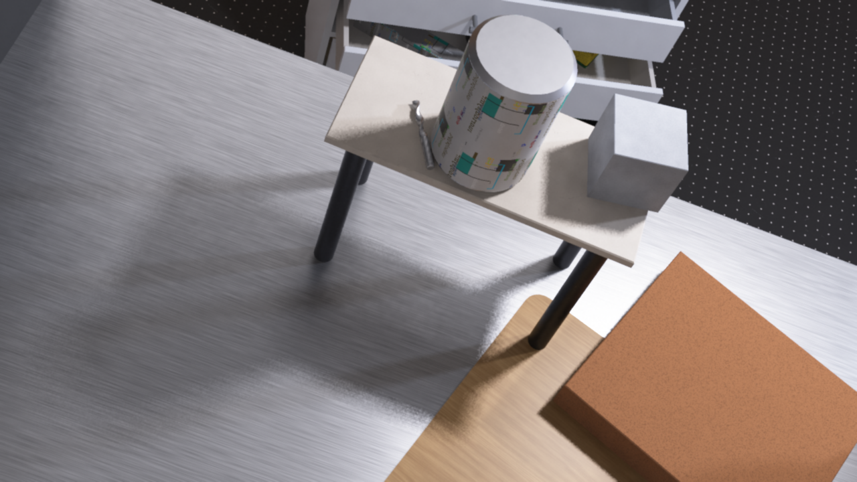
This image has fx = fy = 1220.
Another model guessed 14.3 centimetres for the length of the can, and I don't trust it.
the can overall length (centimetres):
12.6
